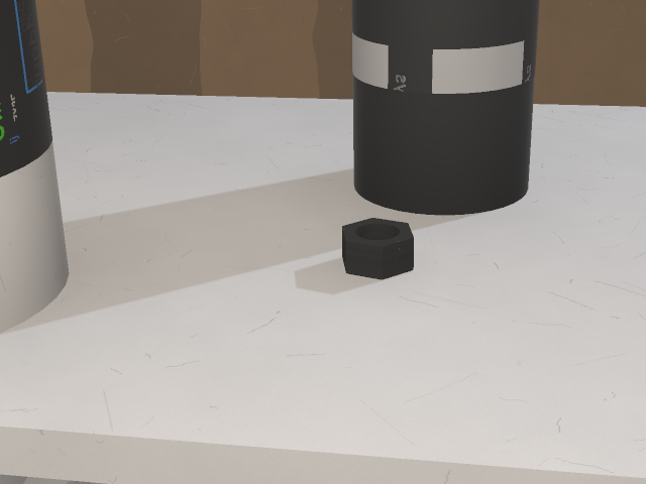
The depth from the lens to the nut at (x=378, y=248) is 29 centimeters.
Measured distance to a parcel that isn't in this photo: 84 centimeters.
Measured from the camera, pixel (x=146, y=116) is 45.2 centimeters away.
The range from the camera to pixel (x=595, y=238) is 31.8 centimeters.
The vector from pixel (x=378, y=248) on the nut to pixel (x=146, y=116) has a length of 19.4 centimeters.
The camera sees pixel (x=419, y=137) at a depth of 33 centimeters.
